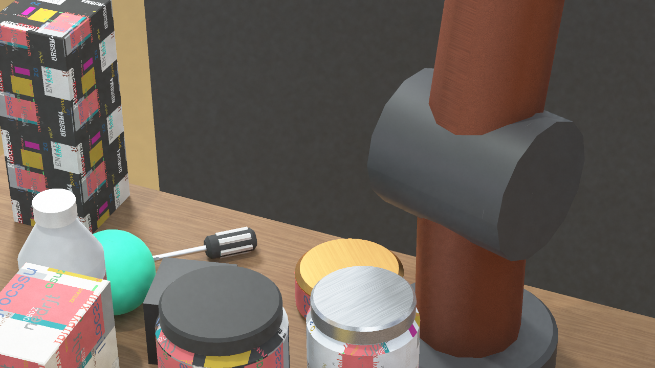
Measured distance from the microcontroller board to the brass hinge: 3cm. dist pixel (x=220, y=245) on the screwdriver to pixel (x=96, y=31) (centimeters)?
About 19.8 centimeters
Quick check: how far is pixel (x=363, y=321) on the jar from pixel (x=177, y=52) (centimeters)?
About 68.4 centimeters
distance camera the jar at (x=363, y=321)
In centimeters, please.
About 102.4 centimeters
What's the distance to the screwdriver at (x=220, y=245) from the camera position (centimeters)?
About 127.7 centimeters
